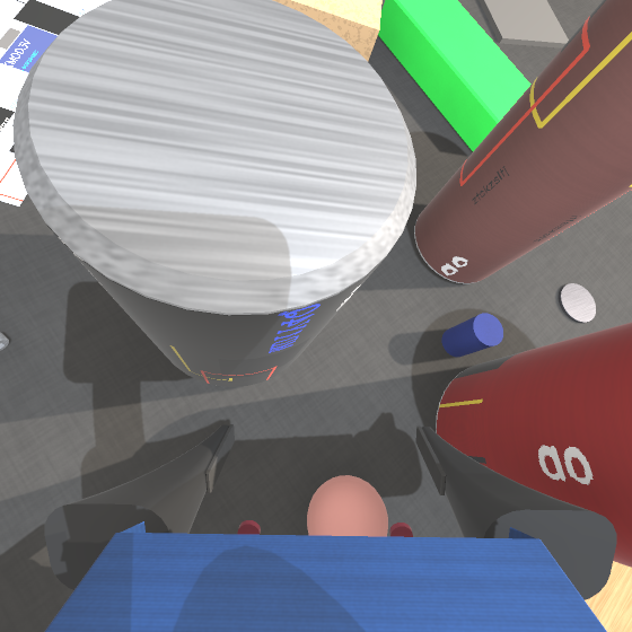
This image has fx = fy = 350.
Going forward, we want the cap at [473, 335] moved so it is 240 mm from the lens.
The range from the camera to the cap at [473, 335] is 161 mm.
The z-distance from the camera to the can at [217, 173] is 59 mm.
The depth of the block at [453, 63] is 218 mm.
